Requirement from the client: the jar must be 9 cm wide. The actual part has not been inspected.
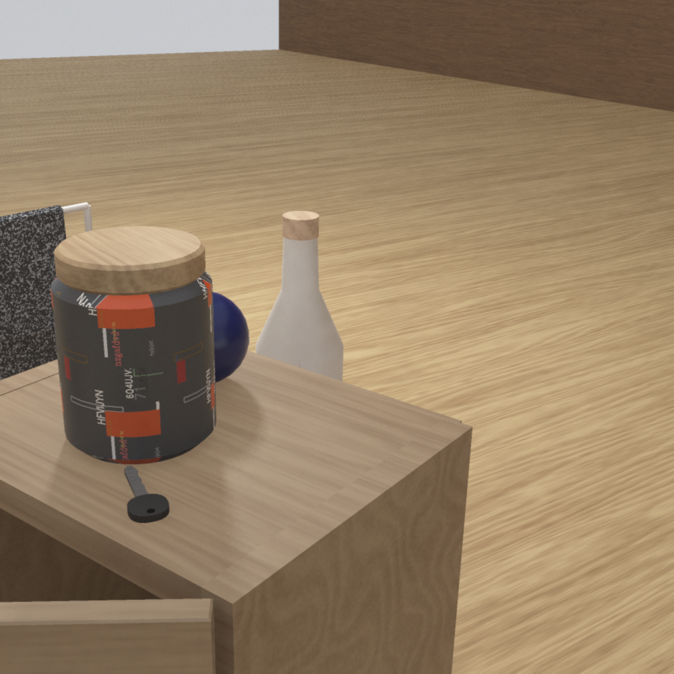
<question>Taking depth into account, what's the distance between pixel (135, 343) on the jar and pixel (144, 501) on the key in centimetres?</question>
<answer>about 7.5 cm</answer>
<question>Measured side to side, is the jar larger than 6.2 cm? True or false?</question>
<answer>true</answer>
